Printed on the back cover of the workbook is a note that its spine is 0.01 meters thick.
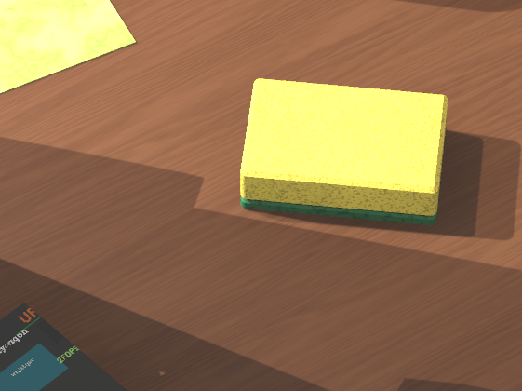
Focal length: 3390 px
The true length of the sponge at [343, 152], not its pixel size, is 0.09 meters.
